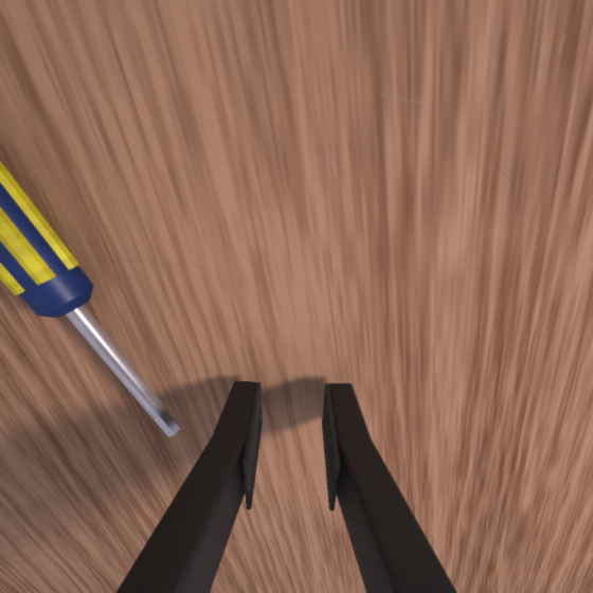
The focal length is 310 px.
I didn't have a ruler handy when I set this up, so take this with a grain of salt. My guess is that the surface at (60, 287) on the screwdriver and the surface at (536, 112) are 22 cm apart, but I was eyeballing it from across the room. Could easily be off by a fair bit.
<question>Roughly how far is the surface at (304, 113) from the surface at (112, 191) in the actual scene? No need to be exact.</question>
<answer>approx. 6 cm</answer>
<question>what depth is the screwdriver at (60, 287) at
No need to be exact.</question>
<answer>approx. 8 cm</answer>
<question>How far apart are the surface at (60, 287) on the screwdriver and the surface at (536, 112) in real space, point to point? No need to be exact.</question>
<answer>approx. 13 cm</answer>
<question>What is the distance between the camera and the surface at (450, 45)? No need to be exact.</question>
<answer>approx. 7 cm</answer>
